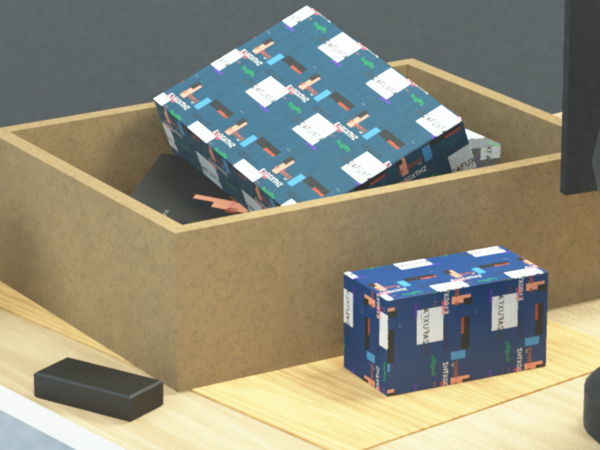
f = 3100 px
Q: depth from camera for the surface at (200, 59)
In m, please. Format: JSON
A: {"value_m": 6.6}
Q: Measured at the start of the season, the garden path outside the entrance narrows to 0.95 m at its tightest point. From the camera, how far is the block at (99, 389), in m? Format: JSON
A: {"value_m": 2.2}
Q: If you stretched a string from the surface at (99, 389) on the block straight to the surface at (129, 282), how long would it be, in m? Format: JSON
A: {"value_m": 0.1}
